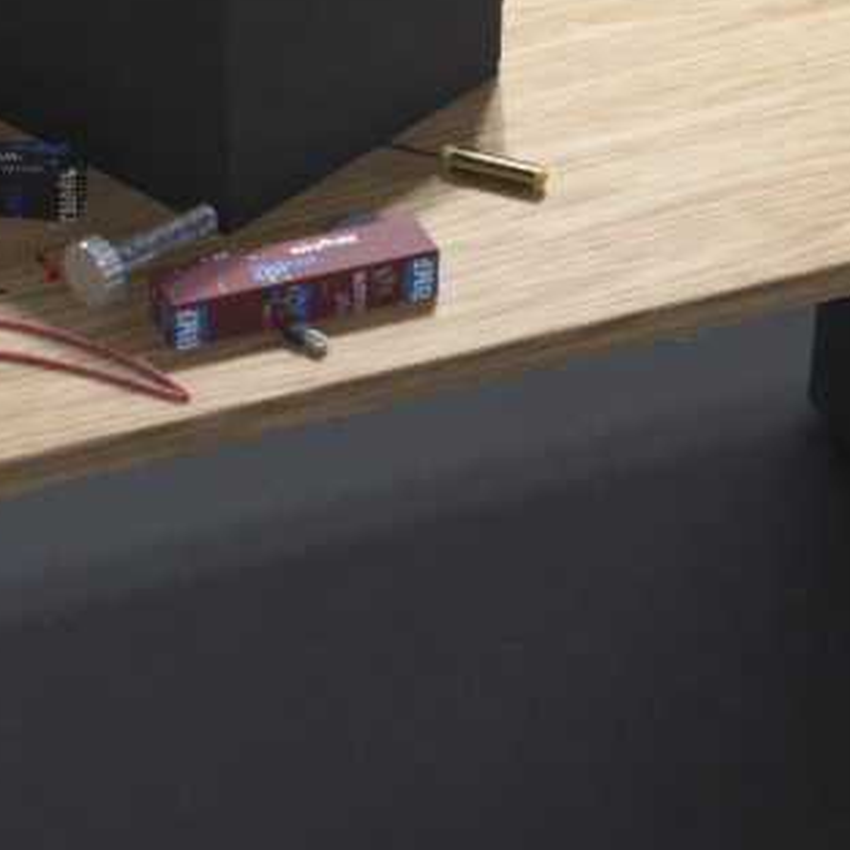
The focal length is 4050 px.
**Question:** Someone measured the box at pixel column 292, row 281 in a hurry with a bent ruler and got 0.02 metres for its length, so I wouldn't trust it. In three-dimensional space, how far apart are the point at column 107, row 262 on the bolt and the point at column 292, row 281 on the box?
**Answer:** 0.13 metres

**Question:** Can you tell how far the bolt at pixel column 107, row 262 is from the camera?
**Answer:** 2.74 metres

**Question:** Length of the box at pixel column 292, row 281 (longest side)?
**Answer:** 0.2 metres

